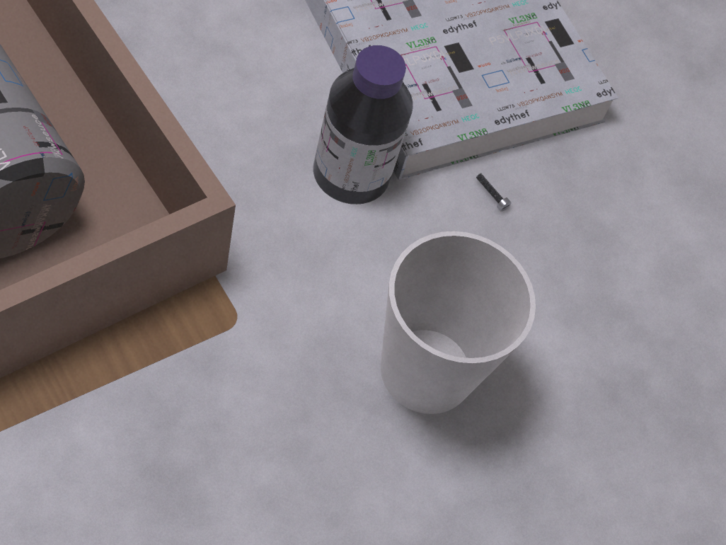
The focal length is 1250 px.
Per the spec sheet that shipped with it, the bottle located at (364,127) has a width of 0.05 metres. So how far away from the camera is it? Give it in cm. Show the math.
True span ≈ 5.0 cm (from the question)
Edges: (324, 114), (404, 134)
Apparent span = √((404 - 324)² + (134 - 114)²) = 82 px
Distance from the camera = focal length · true span / apparent span = 1250 · 5.0 / 82 = 76.2 cm
